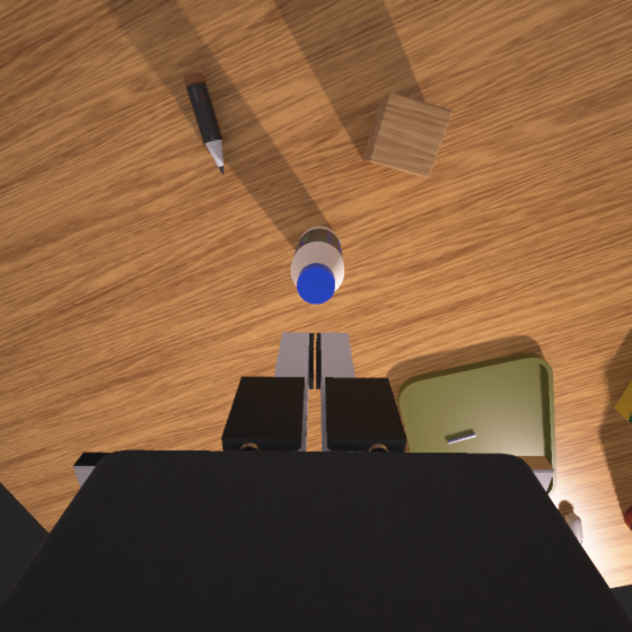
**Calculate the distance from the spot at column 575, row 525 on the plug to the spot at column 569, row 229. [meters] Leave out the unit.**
0.432

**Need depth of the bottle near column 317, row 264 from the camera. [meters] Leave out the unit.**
0.29

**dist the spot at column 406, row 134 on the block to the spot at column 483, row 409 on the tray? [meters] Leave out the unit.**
0.352

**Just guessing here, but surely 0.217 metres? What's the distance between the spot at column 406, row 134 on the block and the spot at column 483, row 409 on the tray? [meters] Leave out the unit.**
0.352

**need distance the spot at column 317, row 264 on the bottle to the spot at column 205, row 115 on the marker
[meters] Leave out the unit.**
0.185

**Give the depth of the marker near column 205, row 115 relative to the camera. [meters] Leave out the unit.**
0.344

